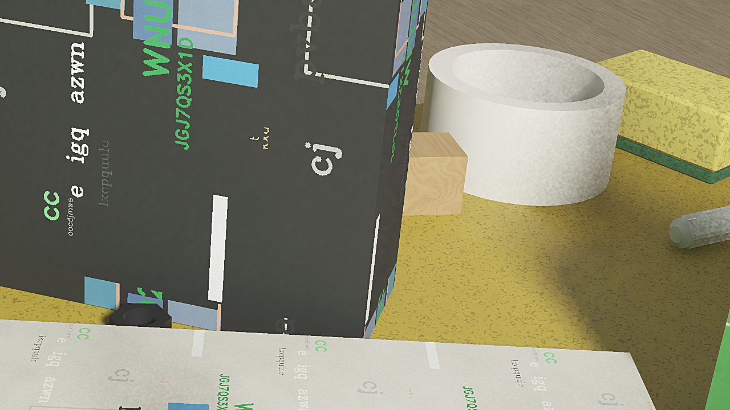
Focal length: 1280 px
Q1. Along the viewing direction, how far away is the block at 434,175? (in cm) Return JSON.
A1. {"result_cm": 57.6}

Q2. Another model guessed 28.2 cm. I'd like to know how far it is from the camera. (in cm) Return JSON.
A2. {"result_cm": 57.6}

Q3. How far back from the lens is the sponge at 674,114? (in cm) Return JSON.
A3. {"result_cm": 65.3}

